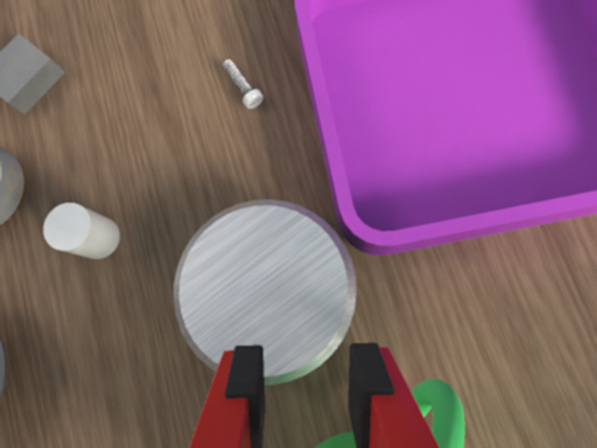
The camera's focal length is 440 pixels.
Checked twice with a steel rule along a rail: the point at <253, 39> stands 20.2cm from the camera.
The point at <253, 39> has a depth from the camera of 20.2cm.
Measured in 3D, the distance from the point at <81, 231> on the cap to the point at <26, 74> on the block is 8.4cm.
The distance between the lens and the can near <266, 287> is 15.1cm.
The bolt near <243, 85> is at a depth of 19cm.
